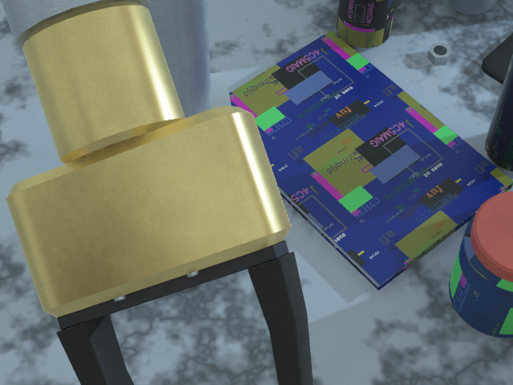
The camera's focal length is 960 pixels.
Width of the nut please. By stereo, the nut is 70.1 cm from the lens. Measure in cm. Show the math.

Distance = 70.1 cm (given)
Edges: (428, 54), (450, 54)
Apparent size = 450 - 428 = 22 px
Actual size = distance * apparent size / focal length = 70.1 * 22 / 960 = 1.6 cm
